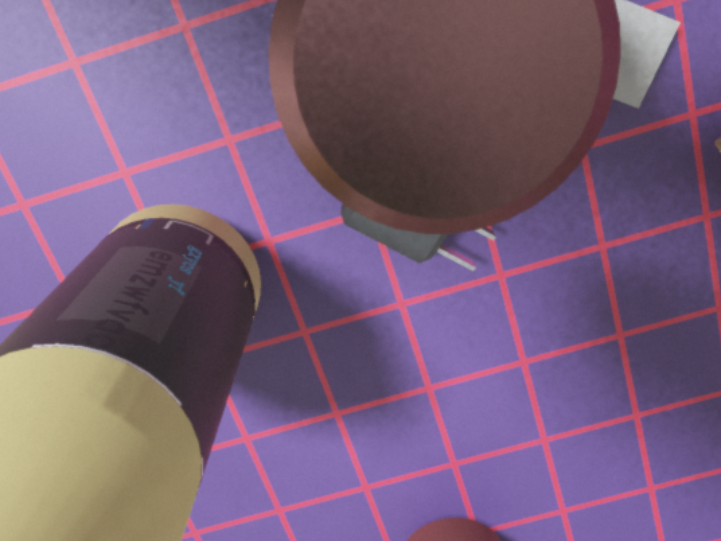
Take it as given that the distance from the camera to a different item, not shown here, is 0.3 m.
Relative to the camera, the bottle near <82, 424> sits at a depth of 0.14 m.
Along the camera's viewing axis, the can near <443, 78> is 0.106 m out.
